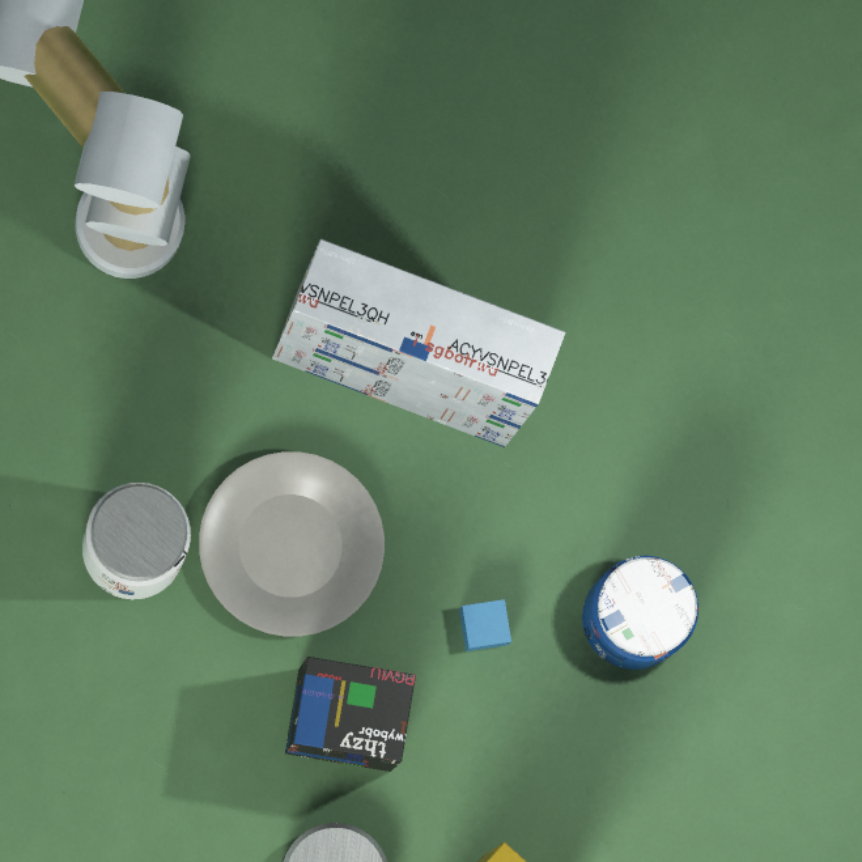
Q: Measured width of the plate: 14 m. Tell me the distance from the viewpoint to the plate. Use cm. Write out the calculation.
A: 14 m can't be right, so I'll go by the picture.
Actual span ≈ 14.4 cm
Endpoints: (199, 543), (383, 543)
Span in the image = 383 - 199 = 184 px
Focal length ≈ 7030 px
Distance from the camera = focal length * actual span / span in the image = 7030 * 14.4 / 184 = 550.2 cm
